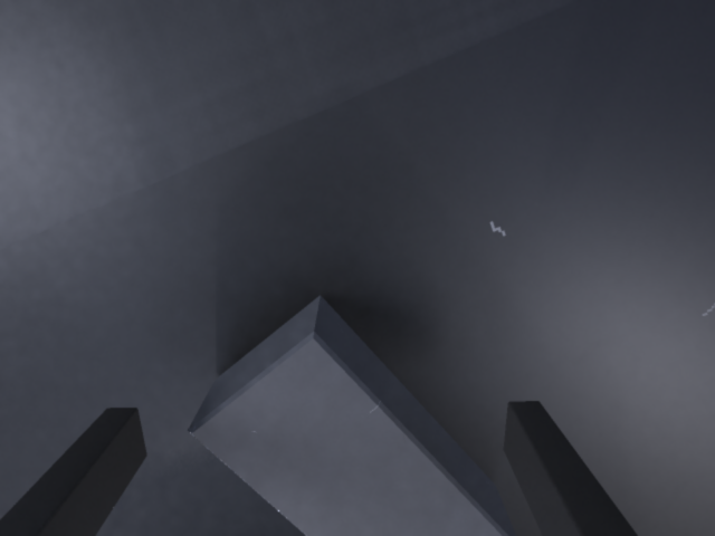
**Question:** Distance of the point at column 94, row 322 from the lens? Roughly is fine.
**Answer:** The range from the camera to the point at column 94, row 322 is 13 centimetres.

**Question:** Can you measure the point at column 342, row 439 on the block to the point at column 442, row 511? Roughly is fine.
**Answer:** The Euclidean distance from the point at column 342, row 439 on the block to the point at column 442, row 511 measures 4 centimetres.

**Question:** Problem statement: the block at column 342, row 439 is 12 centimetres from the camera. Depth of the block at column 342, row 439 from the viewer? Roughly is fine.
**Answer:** The distance from the camera to the block at column 342, row 439 is 12 centimetres.

